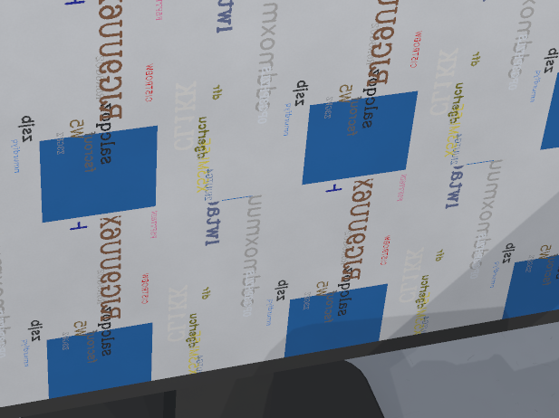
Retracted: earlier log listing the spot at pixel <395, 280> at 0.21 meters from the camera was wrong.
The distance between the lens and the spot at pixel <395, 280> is 0.85 meters.
